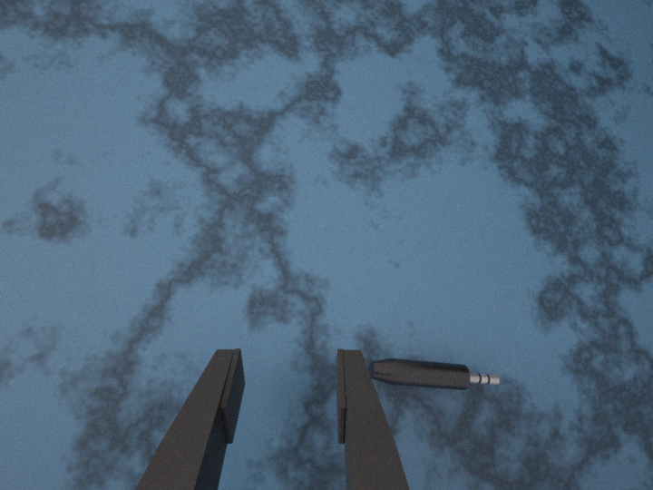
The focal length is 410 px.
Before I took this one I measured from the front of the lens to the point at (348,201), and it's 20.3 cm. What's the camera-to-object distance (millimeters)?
203 millimeters.
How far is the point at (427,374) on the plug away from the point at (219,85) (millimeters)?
Approximately 168 millimeters.
